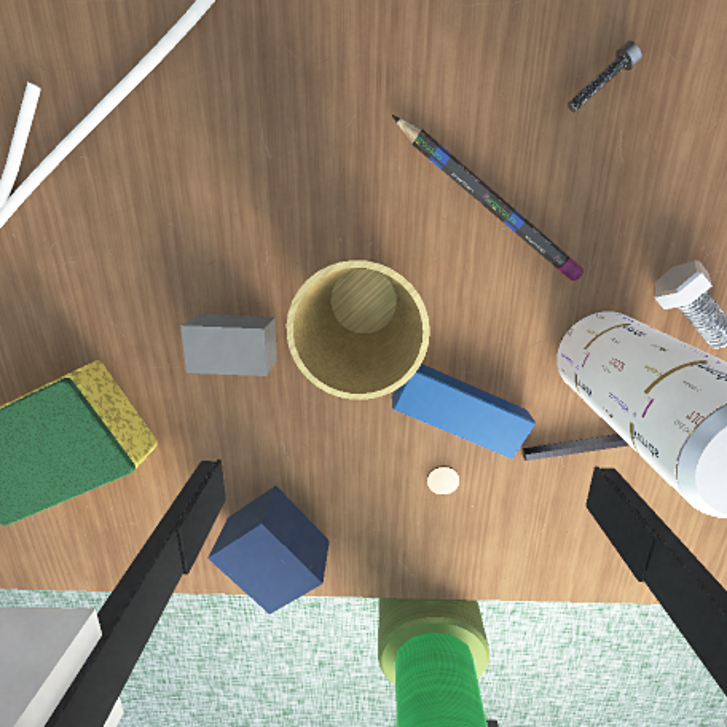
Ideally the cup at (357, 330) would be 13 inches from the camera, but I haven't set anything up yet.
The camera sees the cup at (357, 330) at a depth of 11 inches.
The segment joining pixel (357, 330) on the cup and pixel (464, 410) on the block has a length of 3 inches.
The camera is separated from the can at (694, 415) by 6 inches.
